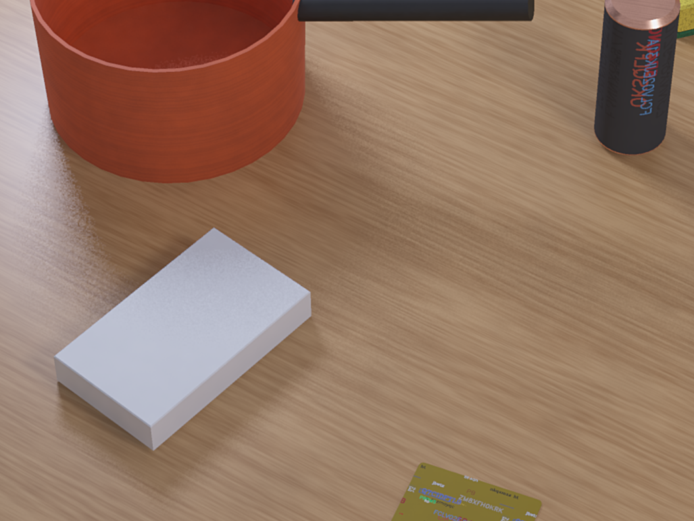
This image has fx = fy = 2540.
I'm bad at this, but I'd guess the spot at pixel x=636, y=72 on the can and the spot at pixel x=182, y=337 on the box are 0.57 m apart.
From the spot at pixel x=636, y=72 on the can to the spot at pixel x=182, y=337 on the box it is 0.37 m.
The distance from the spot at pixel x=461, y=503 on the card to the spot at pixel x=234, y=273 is 0.24 m.
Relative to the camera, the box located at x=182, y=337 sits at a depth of 1.72 m.
